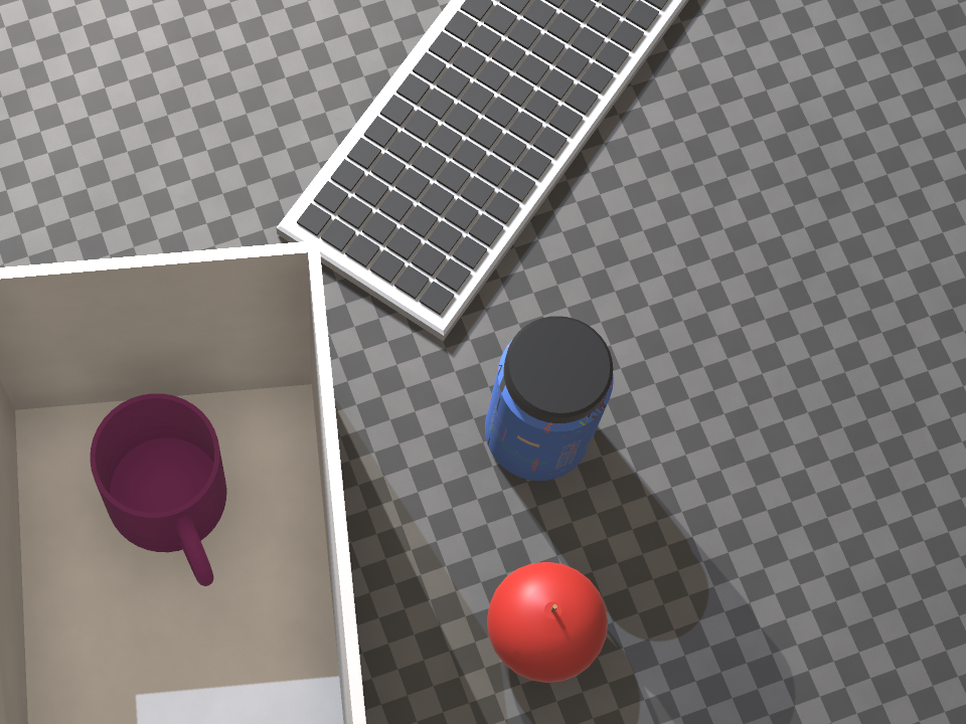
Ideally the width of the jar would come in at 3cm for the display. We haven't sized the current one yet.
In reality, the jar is 6cm wide.
